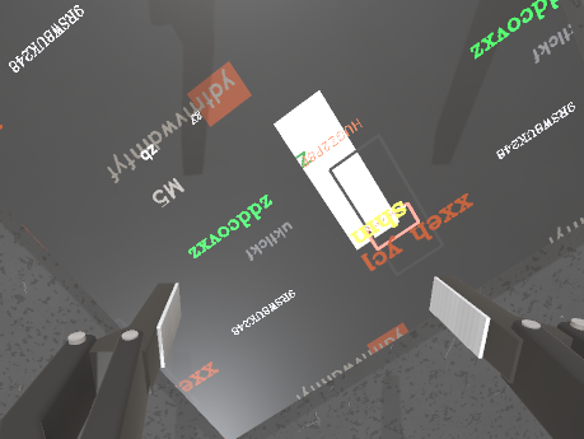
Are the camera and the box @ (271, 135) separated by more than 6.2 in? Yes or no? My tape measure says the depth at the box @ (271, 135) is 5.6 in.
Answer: No
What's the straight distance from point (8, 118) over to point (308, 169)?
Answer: 4.4 in
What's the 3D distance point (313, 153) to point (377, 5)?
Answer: 2.1 in
